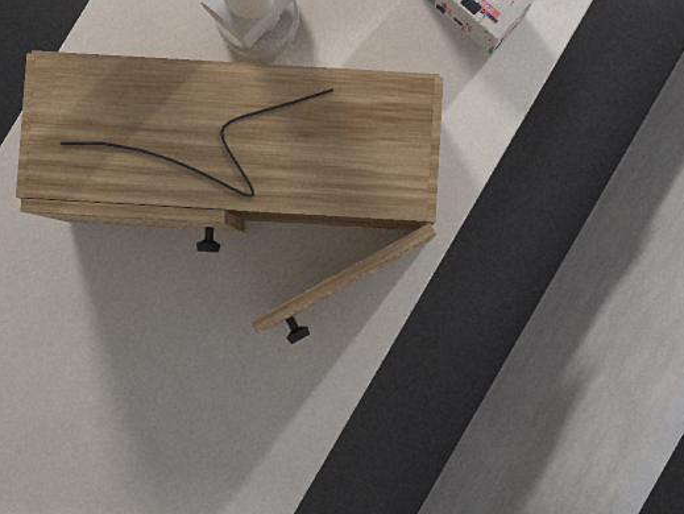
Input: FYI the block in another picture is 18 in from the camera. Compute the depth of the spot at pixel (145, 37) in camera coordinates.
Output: 53.1 in
